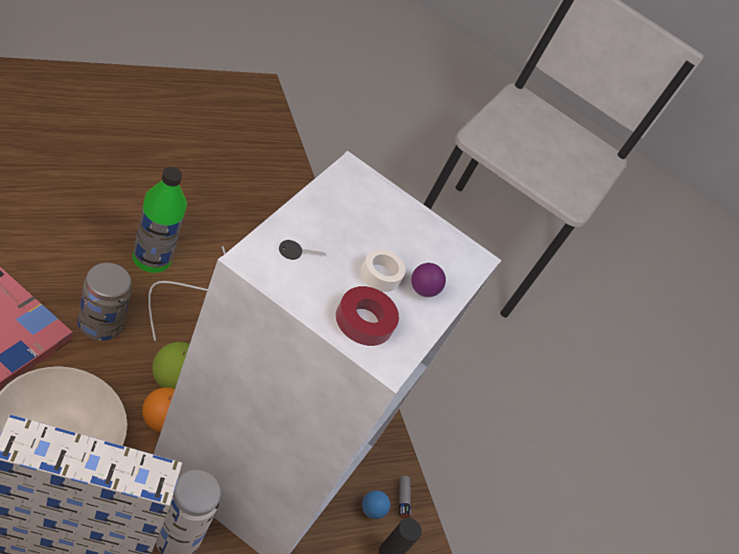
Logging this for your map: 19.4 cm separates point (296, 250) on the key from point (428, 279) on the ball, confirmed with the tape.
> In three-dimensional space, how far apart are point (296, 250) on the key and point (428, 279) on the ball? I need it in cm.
19.4 cm, as you mentioned.
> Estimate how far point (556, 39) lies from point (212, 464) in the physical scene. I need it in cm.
I get 242.7 cm.
